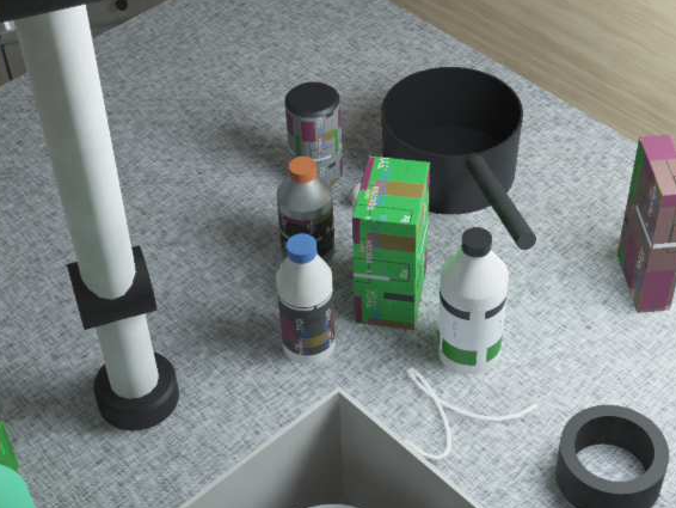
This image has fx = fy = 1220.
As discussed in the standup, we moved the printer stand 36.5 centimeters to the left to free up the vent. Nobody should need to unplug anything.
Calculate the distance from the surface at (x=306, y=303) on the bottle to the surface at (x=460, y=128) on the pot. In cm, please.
43.6 centimeters

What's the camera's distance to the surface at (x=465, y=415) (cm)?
126.9 centimeters

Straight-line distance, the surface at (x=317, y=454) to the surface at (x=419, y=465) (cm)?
12.1 centimeters

